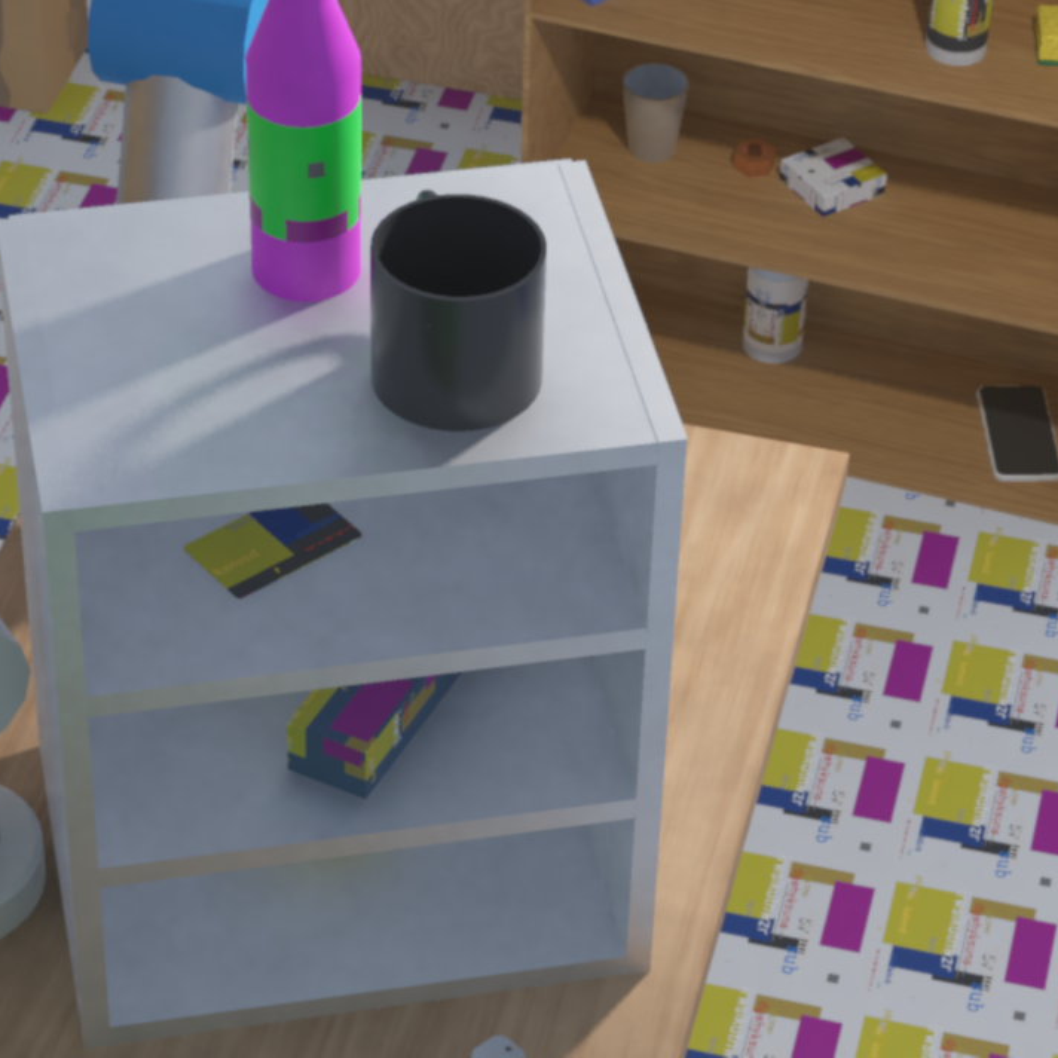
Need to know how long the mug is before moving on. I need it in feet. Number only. 0.4
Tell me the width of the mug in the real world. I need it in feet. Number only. 0.3
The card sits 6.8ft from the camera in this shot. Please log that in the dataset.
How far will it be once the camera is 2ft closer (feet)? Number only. 4.8
